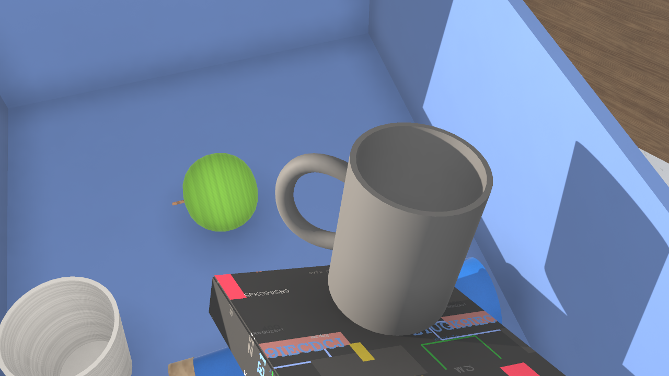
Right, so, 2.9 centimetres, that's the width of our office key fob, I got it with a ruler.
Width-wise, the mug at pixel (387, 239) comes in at 10.3 centimetres.
